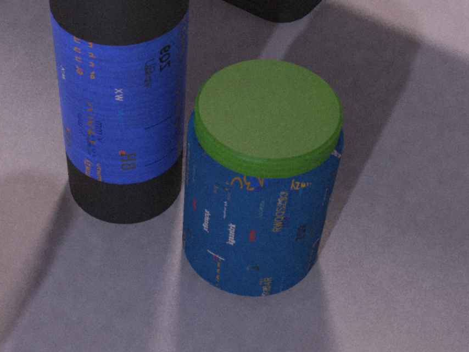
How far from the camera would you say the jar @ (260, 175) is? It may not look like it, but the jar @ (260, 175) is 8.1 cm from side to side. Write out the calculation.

Real span = 8.1 cm (your figure)
Endpoints: (185, 174), (334, 181)
Apparent span = sqrt((334 - 185)**2 + (181 - 174)**2) = 149 px
Focal length ~ 900 px
Depth = focal length * real span / apparent span = 900 * 8.1 / 149 = 48.9 cm
